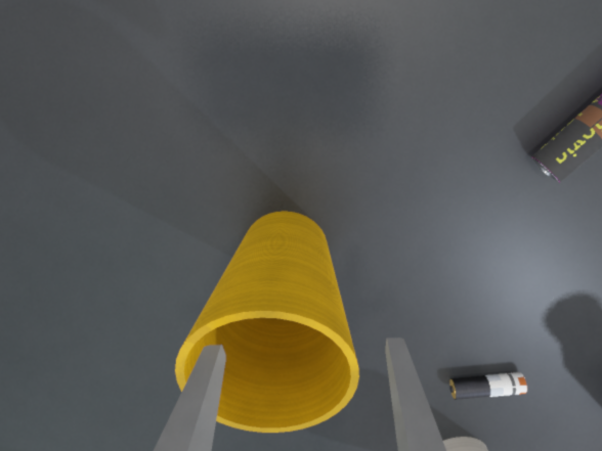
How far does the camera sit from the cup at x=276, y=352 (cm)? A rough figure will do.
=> 18cm
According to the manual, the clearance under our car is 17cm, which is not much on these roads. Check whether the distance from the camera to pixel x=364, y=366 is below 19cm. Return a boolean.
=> false
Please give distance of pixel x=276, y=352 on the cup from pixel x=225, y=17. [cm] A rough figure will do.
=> 15cm
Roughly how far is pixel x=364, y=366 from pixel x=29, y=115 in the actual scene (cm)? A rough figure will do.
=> 24cm
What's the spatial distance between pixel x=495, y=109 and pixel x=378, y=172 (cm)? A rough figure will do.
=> 6cm
